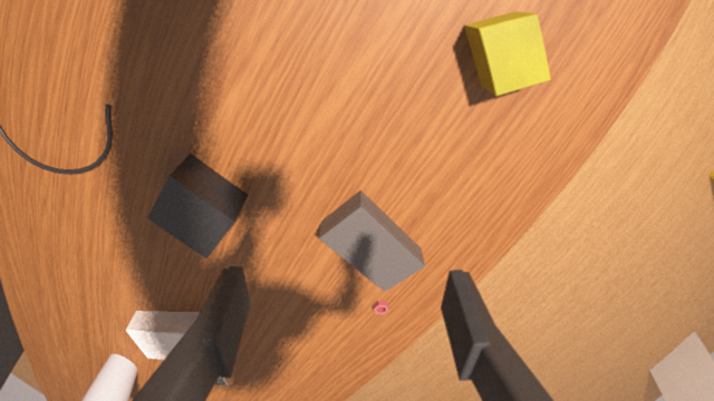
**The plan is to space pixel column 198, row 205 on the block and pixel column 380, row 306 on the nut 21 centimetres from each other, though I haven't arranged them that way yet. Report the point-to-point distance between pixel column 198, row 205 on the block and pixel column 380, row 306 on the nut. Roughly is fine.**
approx 19 centimetres

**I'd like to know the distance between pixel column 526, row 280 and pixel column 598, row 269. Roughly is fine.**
About 41 centimetres, straight-line.

